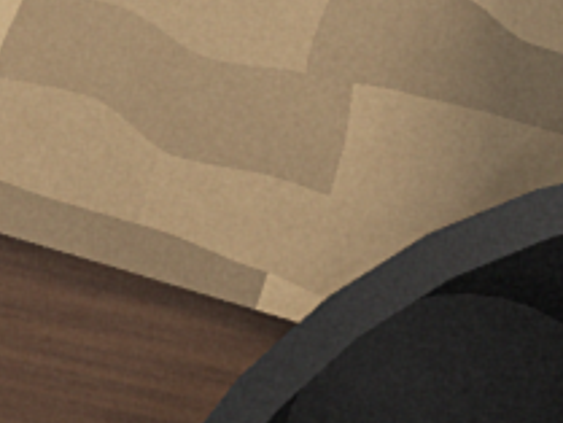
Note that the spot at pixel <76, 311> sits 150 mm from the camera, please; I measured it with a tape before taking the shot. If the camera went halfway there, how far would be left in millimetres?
75 mm
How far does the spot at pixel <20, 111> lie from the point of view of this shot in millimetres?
~148 mm
